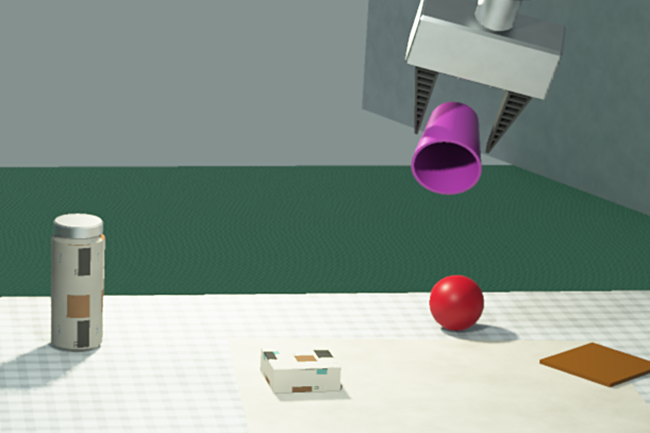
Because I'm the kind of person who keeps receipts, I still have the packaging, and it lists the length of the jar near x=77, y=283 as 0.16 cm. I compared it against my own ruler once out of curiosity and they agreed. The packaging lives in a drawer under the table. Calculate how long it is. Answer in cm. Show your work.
0.16 cm can't be right, so I'll go by the picture.
Distance from the camera ≈ 237.5 cm
Edge pixels: (76, 351), (78, 214)
Apparent size = √((78 - 76)² + (351 - 214)²) = 137 px
Focal length ≈ 2060 px
Physical size = distance from the camera · apparent size / focal length = 237.5 · 137 / 2060 = 15.8 cm
